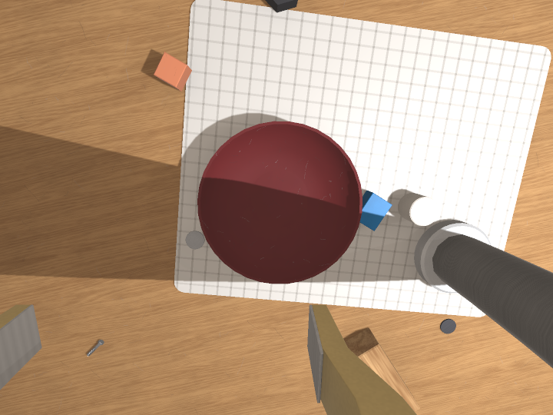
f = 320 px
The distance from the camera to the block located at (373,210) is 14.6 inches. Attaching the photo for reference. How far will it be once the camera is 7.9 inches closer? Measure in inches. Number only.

6.7

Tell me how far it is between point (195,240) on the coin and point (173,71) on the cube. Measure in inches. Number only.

7.4

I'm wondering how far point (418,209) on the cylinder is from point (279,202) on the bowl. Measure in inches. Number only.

6.1

